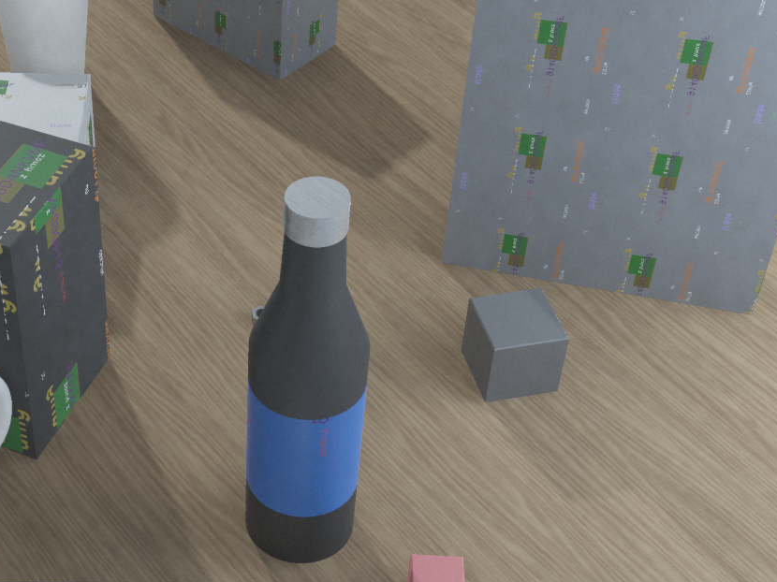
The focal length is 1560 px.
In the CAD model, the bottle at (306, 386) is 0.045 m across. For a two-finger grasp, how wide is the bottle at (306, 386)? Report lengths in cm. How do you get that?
Physical size = 4.5 cm (from the question)
No estimate is needed, so the answer is 4.5 cm.
